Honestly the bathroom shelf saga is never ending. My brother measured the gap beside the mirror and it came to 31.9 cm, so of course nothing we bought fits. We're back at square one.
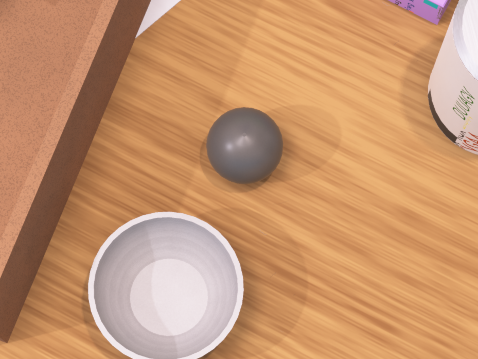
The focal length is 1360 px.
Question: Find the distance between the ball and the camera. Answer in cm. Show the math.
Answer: Real size ≈ 4.2 cm
Endpoints: (206, 145), (282, 145)
Size in the image = 282 − 206 = 76 px
Depth = focal length × real size / size in the image = 1360 × 4.2 / 76 = 75.2 cm
